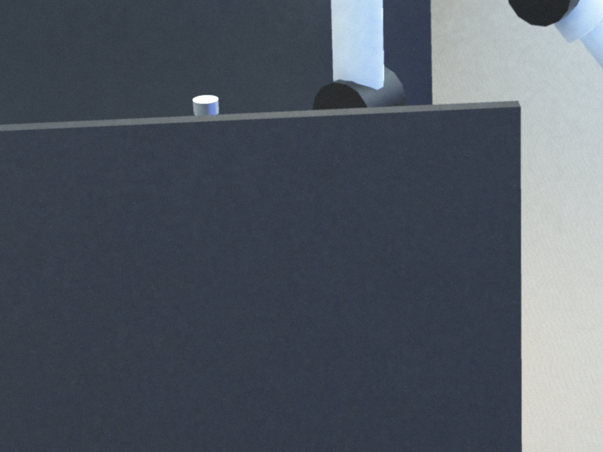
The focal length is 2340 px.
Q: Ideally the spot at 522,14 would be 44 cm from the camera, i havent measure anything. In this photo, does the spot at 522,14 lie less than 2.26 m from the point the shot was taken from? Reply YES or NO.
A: NO.
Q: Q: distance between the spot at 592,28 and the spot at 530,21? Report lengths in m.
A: 0.08 m.
